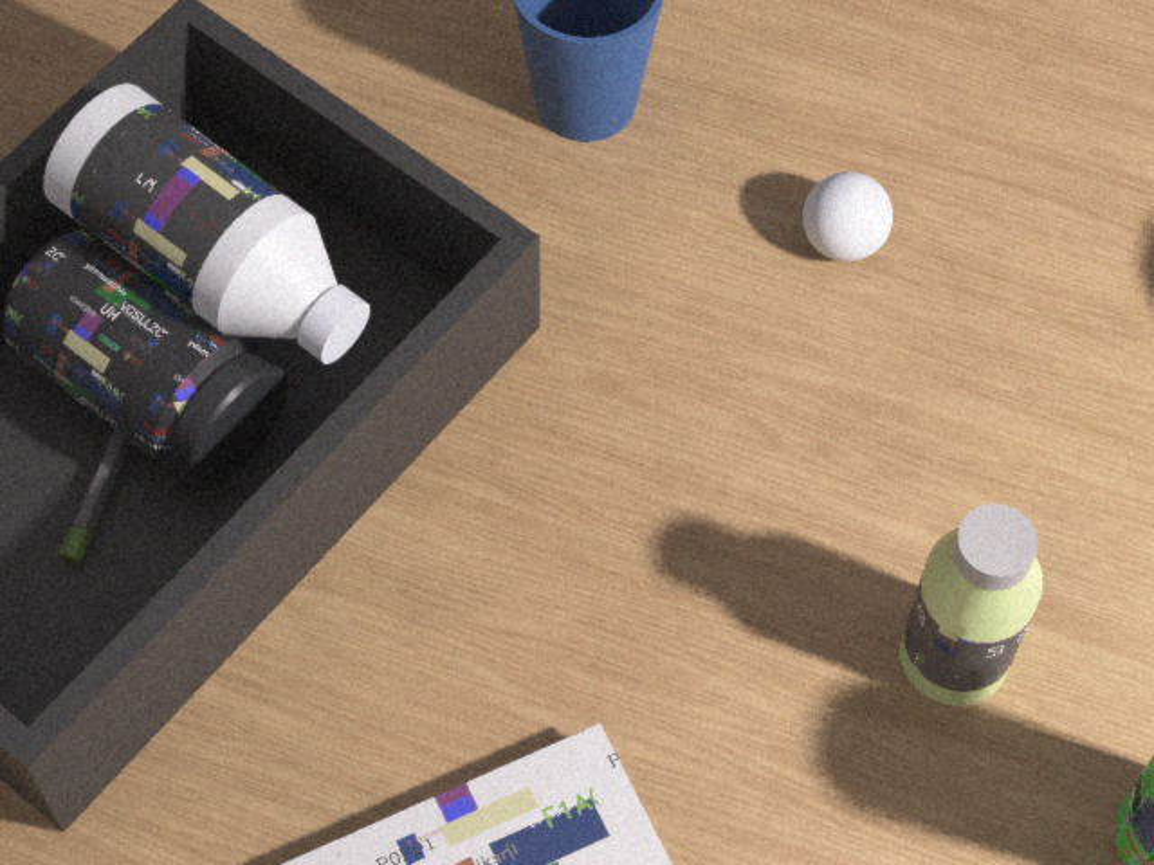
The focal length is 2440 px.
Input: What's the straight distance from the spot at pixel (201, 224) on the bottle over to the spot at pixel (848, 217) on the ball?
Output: 284 millimeters.
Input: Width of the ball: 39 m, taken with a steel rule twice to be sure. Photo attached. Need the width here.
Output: 39 m can't be right. It looks like about 39 millimeters.
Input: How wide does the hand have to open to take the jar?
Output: 59 millimeters.
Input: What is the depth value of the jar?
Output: 995 millimeters.
